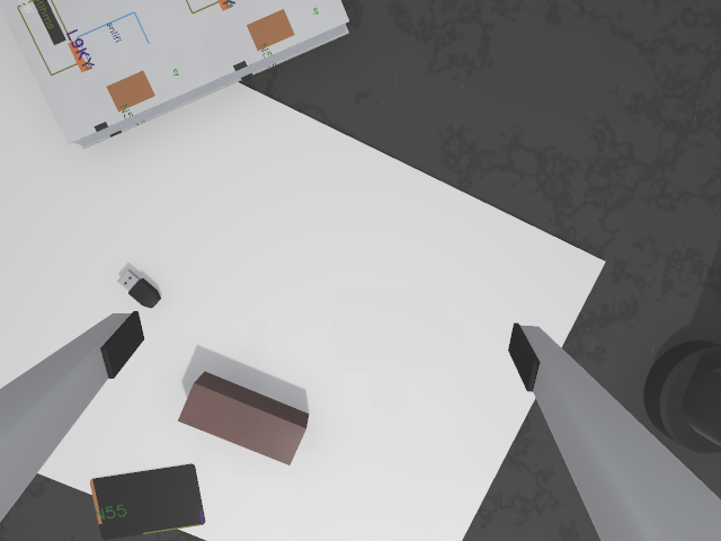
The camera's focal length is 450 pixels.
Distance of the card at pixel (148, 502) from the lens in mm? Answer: Around 370 mm.
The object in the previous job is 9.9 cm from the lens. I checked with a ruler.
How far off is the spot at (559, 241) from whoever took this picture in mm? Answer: Around 363 mm.
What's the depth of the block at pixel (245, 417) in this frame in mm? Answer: Around 339 mm.
